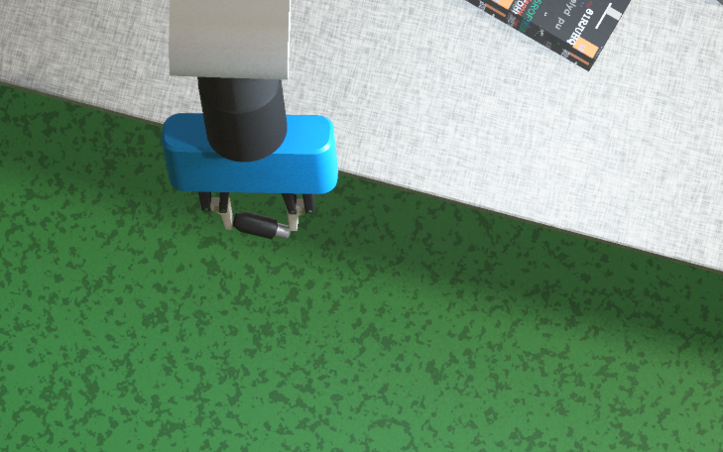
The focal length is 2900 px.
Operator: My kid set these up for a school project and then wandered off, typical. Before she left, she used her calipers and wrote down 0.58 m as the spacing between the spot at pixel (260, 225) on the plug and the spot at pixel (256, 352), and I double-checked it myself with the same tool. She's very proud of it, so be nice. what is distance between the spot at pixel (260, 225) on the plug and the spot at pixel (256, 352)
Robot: 0.58 m
